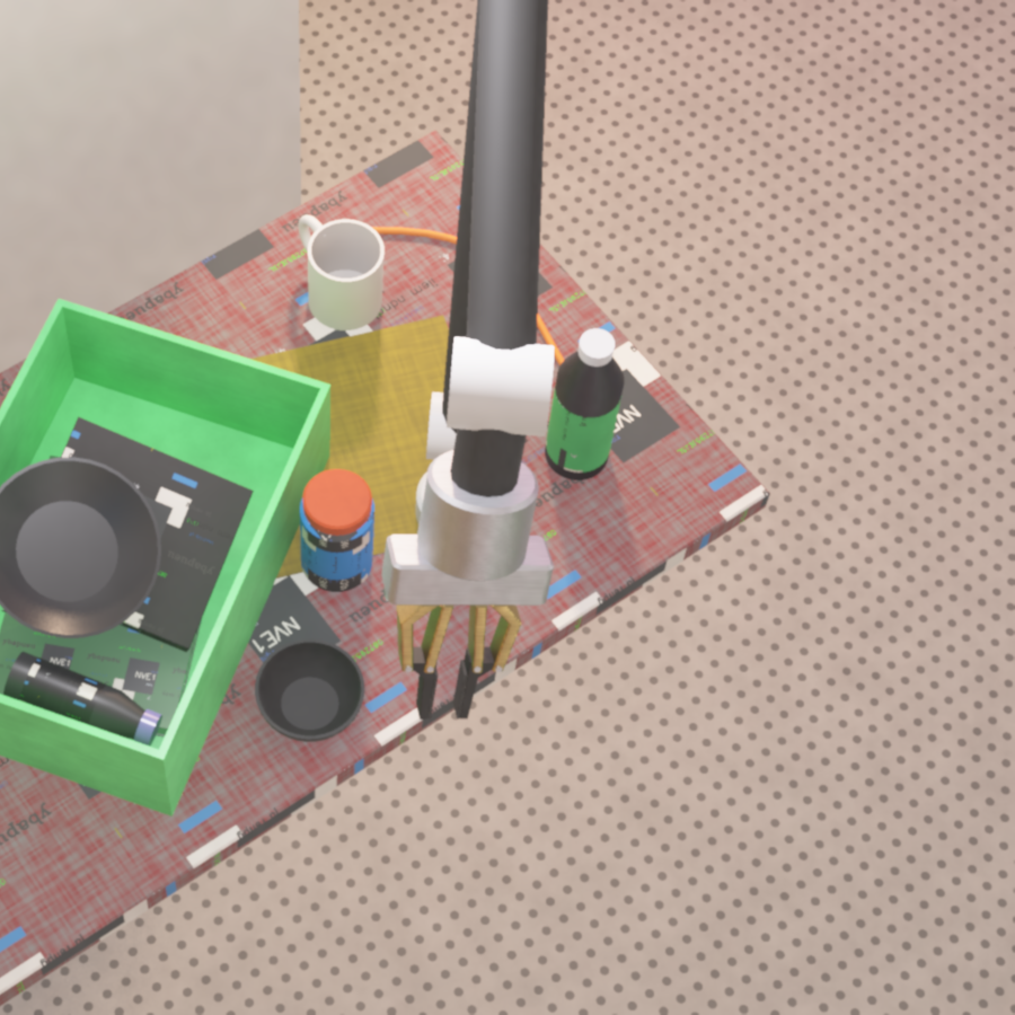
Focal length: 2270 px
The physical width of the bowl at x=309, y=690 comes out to 0.3 ft.
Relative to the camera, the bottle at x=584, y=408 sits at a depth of 6.5 ft.
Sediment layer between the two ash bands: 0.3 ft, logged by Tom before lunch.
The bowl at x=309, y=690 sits 6.5 ft from the camera.
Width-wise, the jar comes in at 0.2 ft.
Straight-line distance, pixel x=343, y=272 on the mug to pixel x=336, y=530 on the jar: 1.2 ft.
